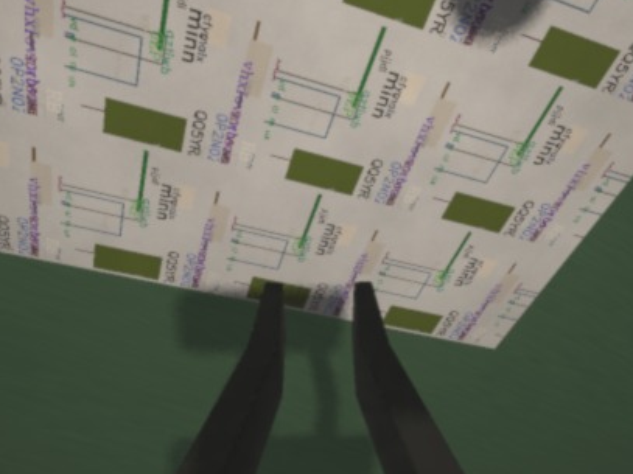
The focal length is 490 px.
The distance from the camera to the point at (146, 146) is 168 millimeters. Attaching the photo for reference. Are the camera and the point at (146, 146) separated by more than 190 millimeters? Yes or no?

no

